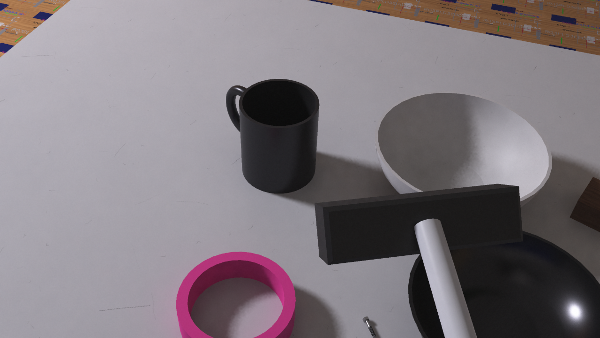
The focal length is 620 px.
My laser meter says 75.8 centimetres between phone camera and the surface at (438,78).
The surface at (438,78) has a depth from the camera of 75.8 centimetres.
